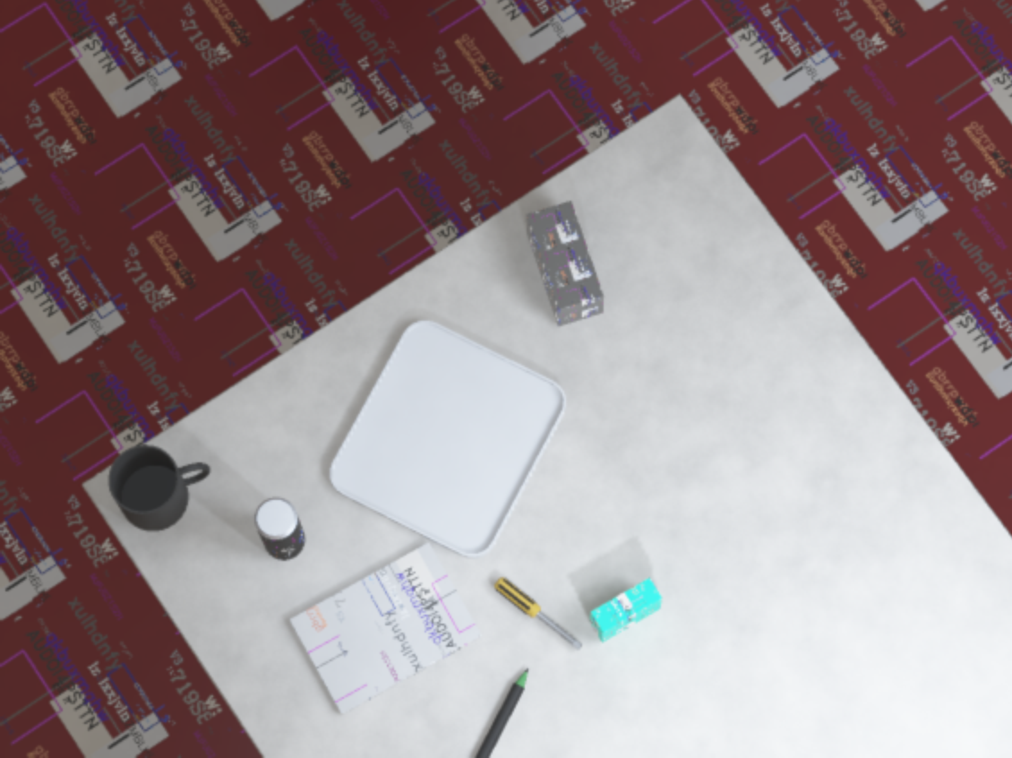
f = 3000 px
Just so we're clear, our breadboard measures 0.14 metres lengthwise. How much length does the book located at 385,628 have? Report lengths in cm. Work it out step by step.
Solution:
Depth ≈ 377.5 cm
Endpoints: (315, 667), (455, 589)
Size in pixels = √((455 − 315)² + (667 − 589)²) = 160 px
Real size = depth × size in pixels ÷ focal length = 377.5 × 160 ÷ 3000 = 20.1 cm
